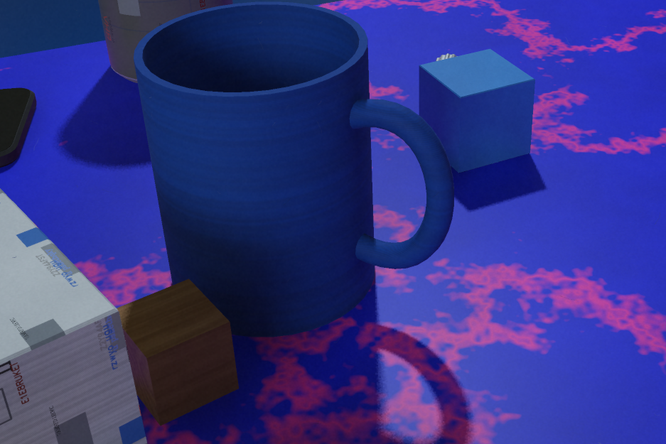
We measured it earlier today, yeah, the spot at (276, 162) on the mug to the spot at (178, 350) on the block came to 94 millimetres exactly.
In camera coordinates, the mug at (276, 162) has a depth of 448 millimetres.
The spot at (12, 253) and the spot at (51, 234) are 214 millimetres apart.
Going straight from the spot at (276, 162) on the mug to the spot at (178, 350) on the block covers 94 millimetres.
